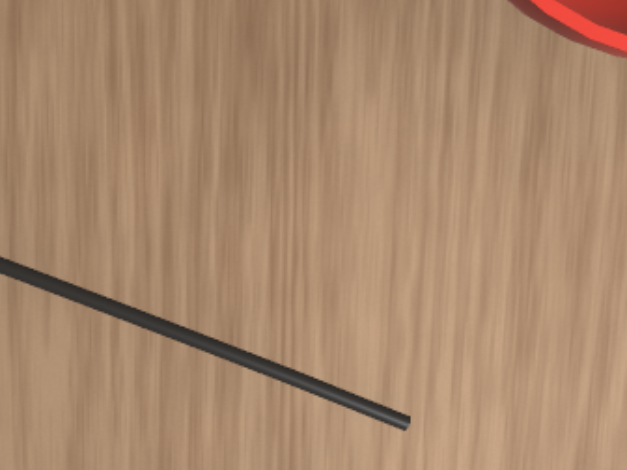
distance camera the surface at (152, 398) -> Roughly 184 millimeters from the viewpoint.
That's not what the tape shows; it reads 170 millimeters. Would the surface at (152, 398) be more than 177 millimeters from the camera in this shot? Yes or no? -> No.
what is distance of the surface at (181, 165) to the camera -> 168 millimeters.
